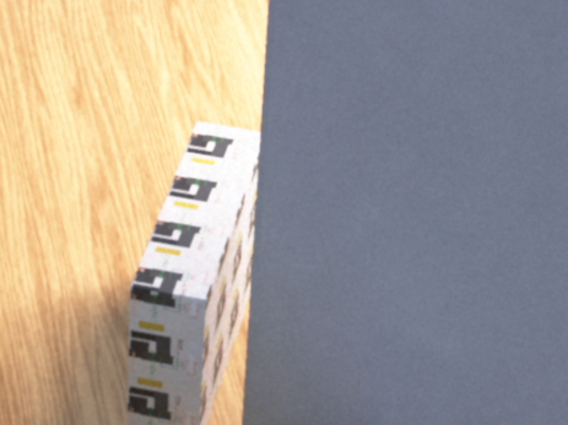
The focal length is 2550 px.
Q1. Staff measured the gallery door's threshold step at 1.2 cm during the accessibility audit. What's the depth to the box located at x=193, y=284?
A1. about 191 cm

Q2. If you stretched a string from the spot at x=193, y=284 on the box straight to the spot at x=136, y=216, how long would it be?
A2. about 31 cm

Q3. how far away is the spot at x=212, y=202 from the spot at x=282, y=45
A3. about 32 cm

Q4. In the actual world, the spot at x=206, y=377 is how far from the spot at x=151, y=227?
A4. about 26 cm

